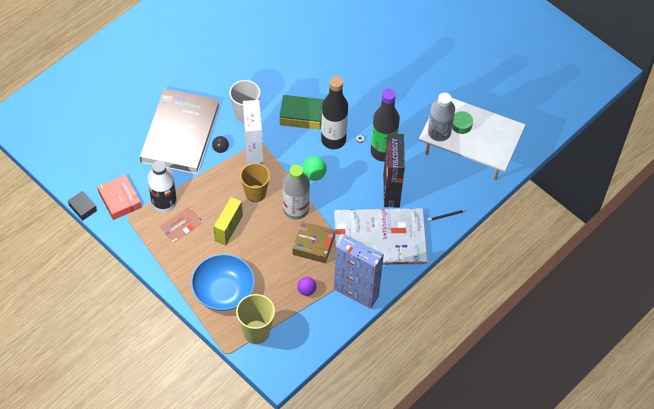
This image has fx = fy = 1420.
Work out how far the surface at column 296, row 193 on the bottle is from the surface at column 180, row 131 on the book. 0.37 m
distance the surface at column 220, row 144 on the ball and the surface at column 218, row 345 0.5 m
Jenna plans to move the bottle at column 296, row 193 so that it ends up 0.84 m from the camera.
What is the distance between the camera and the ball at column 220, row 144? 3.32 m
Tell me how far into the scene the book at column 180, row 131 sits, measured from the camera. 3.35 m
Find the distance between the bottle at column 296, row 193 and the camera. 3.16 m
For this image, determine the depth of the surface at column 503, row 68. 3.5 m
